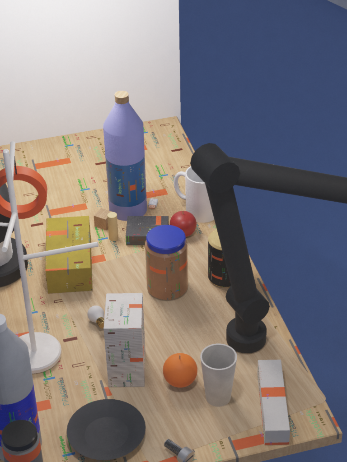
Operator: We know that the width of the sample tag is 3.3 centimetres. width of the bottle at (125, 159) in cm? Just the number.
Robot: 9
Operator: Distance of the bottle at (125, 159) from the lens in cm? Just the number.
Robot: 233
